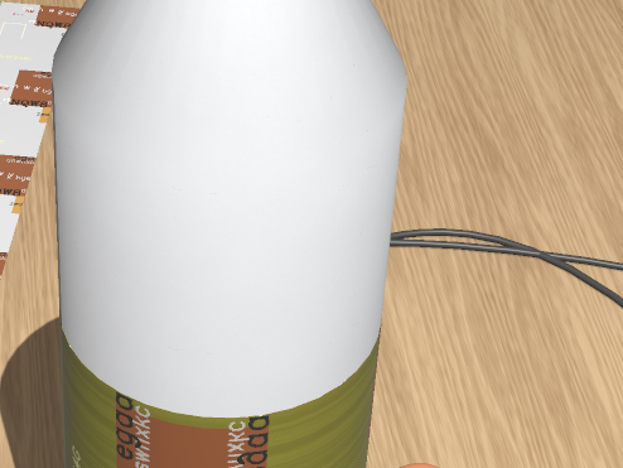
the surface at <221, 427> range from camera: 49.3cm.
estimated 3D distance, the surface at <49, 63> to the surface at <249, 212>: 44.9cm.
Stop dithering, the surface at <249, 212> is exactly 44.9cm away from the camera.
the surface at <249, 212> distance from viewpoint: 44.9cm.
